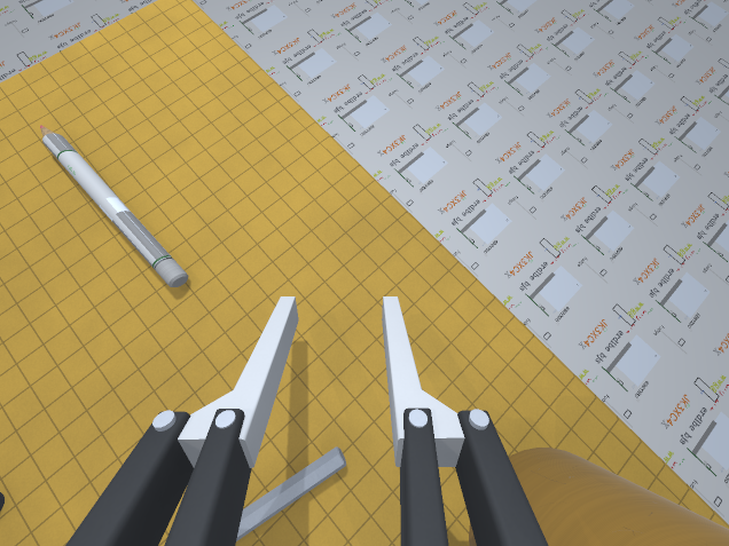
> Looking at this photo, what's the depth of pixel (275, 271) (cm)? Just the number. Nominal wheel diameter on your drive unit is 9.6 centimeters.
14.6
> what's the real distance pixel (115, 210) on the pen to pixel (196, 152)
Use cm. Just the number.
5.1
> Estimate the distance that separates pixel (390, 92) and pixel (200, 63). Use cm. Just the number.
93.1
